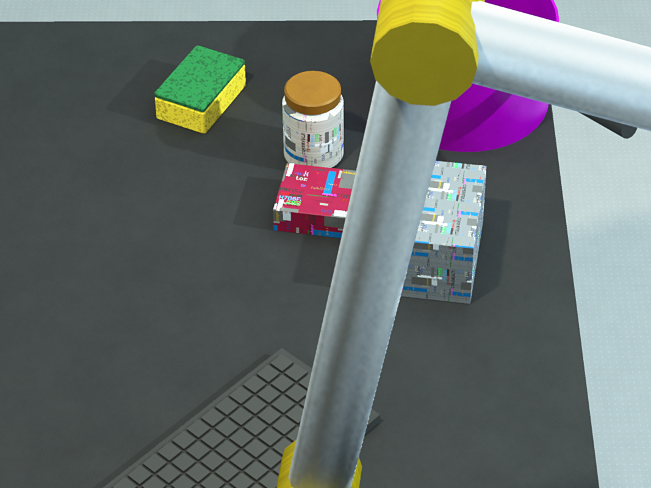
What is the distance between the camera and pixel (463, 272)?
About 1.95 meters.
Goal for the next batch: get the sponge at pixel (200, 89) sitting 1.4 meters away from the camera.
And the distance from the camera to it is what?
Depth: 2.17 meters.
